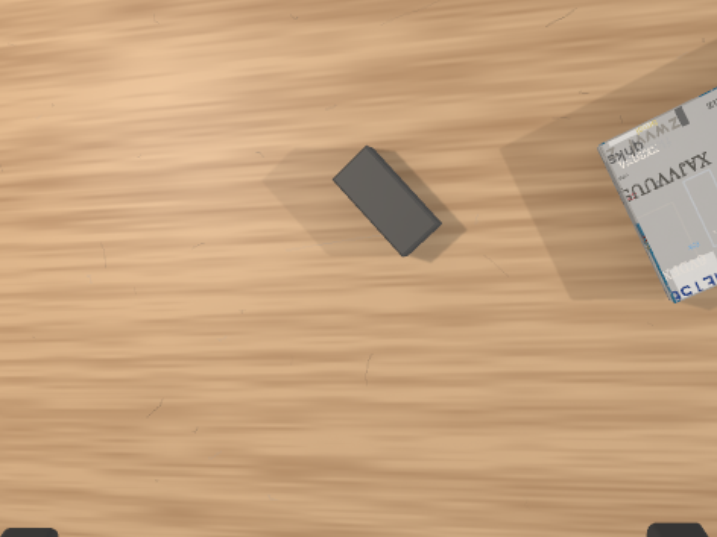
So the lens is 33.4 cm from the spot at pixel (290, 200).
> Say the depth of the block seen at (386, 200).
About 31 cm.
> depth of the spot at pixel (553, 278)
About 31.1 cm.
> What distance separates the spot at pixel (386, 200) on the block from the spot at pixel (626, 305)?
About 10 cm.
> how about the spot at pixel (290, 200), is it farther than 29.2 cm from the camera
Yes.
